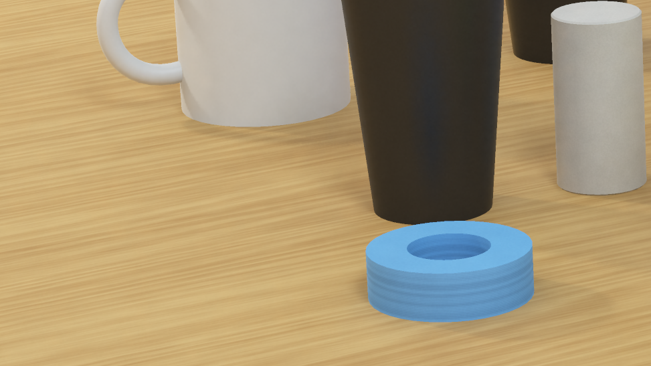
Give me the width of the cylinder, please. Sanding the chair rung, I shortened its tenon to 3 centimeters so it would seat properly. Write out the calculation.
Distance from the camera ≈ 131.5 cm
Edge pixels: (554, 100), (644, 96)
Size in pixels = sqrt((644 - 554)^2 + (100 - 96)^2) = 90 px
Focal length ≈ 3180 px
Physical size = distance from the camera * size in pixels / focal length = 131.5 * 90 / 3180 = 3.7 cm
